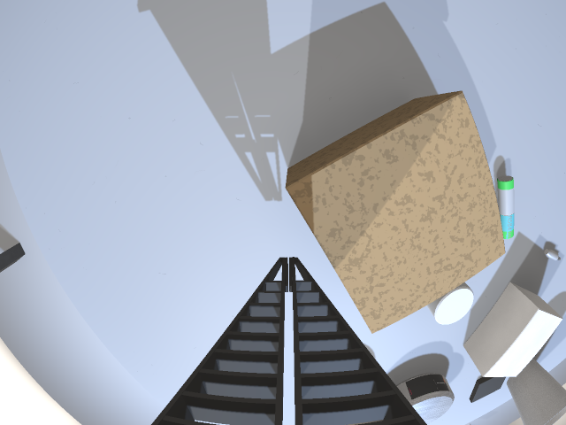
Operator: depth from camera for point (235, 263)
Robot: approx. 18.9cm
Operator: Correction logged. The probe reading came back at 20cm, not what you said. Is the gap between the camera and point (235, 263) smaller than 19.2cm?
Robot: no
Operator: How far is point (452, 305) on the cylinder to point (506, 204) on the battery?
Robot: approx. 9.3cm
